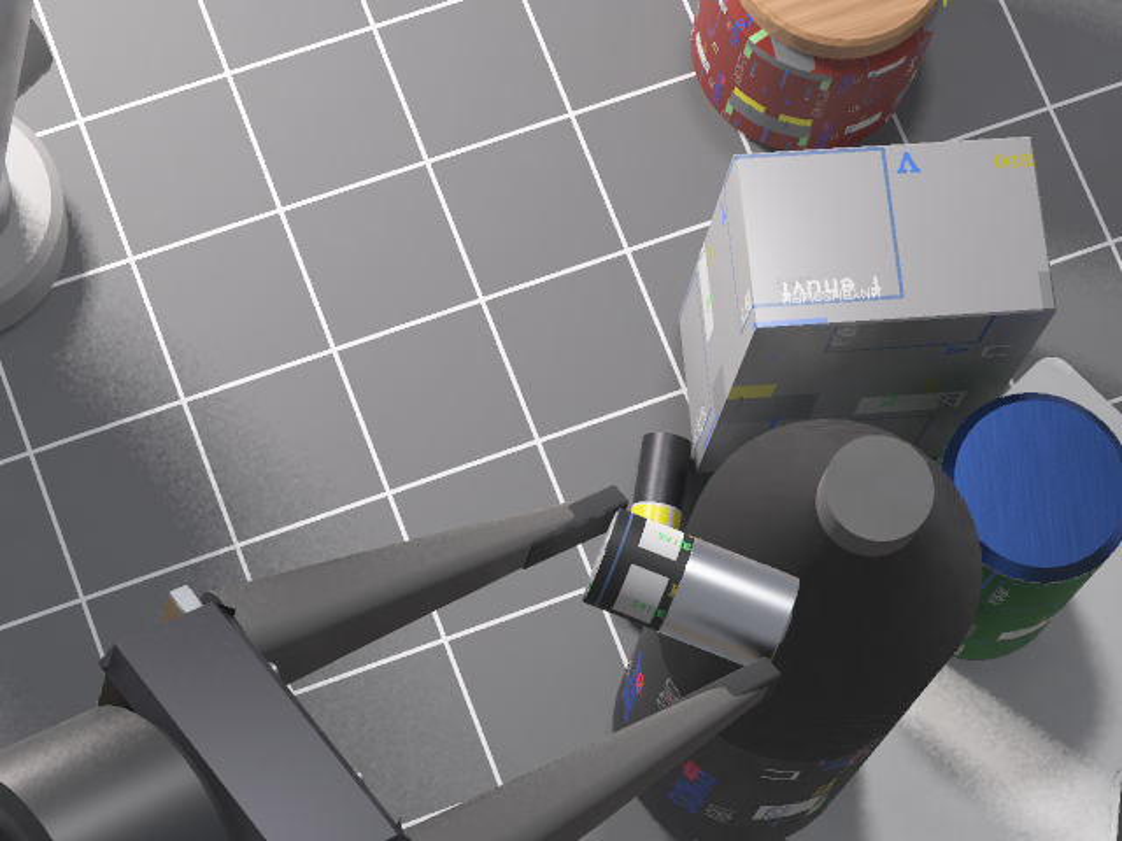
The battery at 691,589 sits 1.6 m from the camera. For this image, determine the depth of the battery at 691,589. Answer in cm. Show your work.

Depth = 160.0 cm (from the question)
No estimate is needed, so the answer is 160.0 cm.
